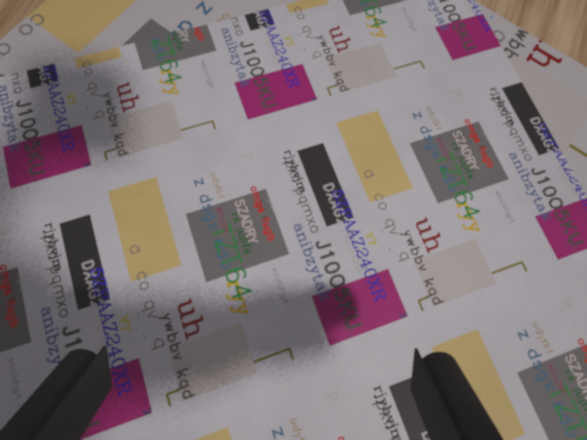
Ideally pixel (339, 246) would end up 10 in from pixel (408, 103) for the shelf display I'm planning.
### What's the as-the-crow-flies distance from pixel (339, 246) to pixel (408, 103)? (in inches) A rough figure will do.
about 3 in

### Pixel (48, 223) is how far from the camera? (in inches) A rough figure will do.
about 6 in

